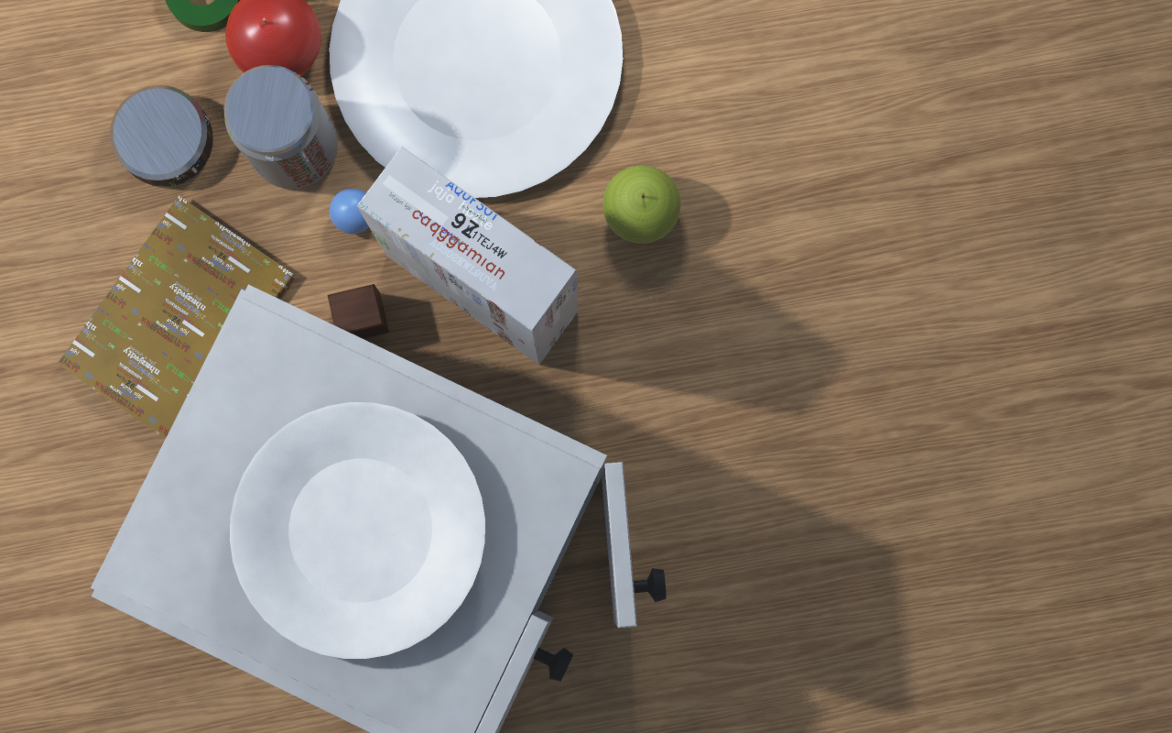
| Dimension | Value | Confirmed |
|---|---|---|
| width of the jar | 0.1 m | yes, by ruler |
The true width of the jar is 0.1 m.
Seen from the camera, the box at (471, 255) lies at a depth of 1.83 m.
